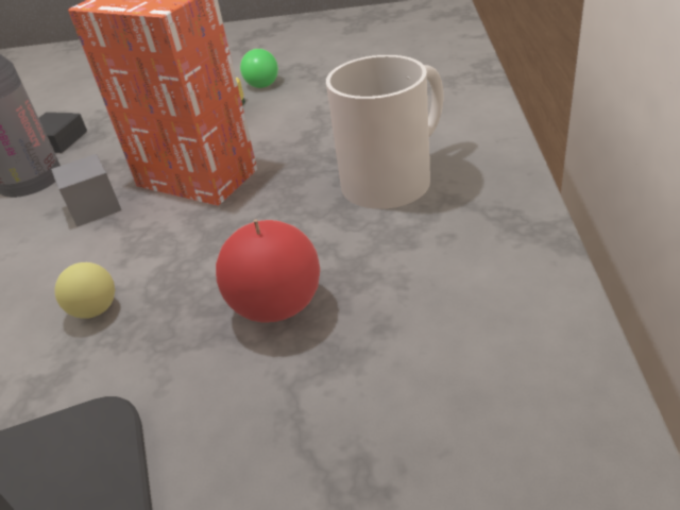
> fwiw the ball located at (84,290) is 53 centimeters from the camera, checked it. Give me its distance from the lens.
53 centimeters
